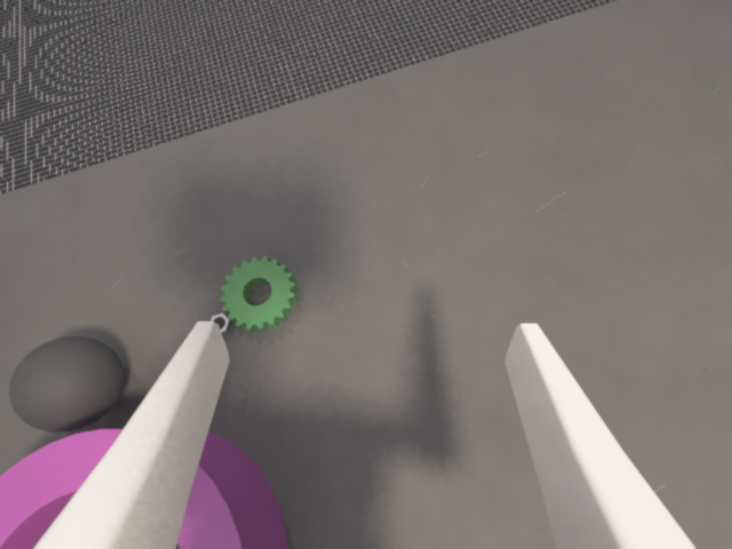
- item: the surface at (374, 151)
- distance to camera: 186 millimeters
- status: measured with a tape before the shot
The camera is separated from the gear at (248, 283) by 162 millimeters.
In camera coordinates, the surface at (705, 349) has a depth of 145 millimeters.
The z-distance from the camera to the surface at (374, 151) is 186 millimeters.
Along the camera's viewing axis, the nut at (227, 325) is 159 millimeters out.
